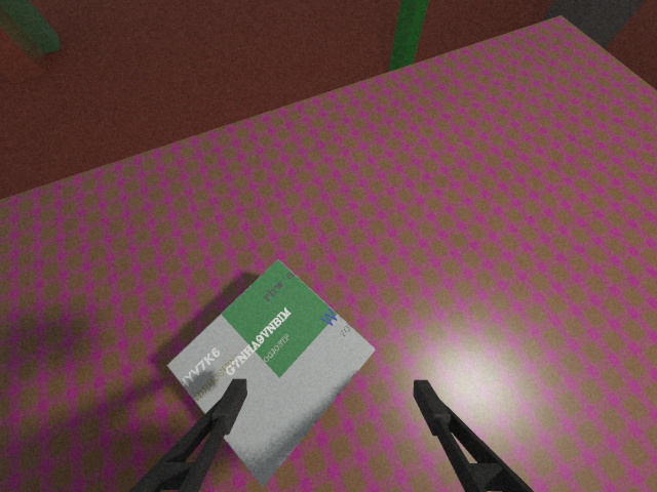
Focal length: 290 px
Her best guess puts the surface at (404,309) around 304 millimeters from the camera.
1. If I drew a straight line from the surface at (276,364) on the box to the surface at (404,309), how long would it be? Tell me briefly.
About 134 millimeters, straight-line.
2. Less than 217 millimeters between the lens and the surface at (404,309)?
No
